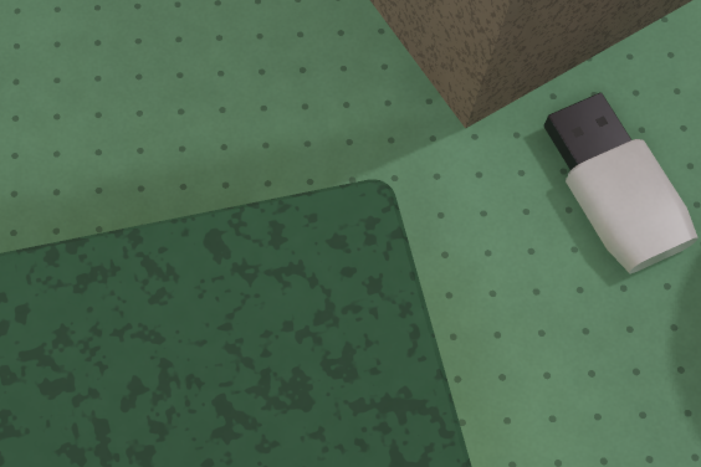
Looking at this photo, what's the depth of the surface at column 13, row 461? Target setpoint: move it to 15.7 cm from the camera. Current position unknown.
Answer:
18.6 cm
